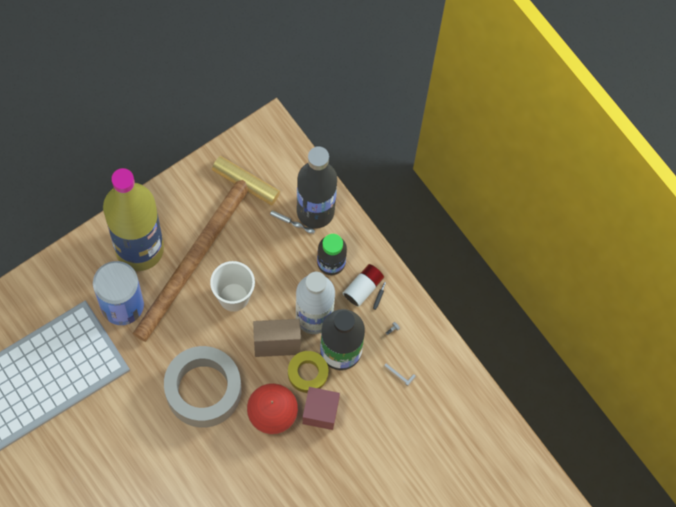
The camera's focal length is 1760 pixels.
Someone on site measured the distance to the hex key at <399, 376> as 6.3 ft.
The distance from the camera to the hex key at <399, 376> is 6.3 ft.
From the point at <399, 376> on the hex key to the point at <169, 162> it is 2.8 ft.
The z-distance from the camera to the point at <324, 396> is 6.2 ft.
